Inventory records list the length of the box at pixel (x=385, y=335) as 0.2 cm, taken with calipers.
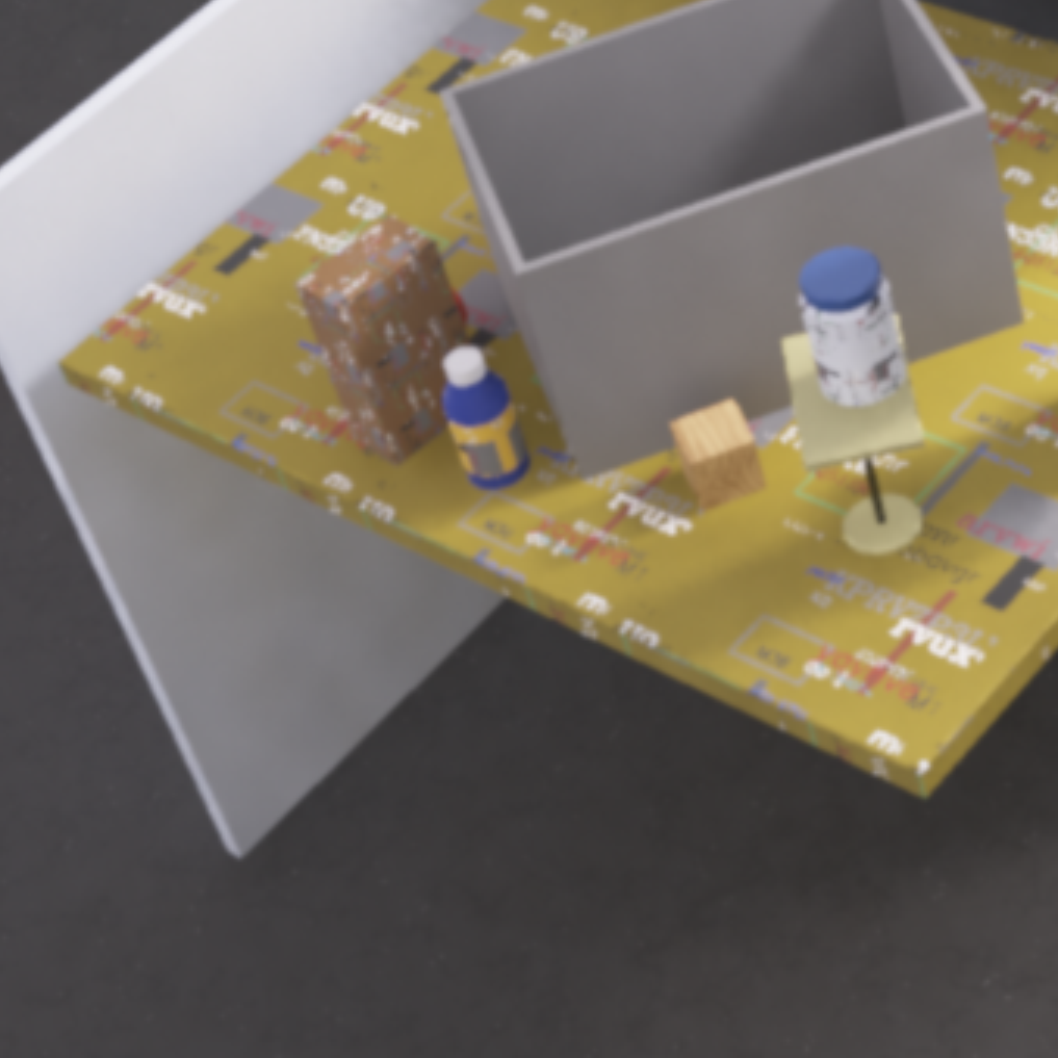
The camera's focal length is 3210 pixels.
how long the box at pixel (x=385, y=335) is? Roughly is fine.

0.2 cm can't be right. It looks like about 0.2 metres.

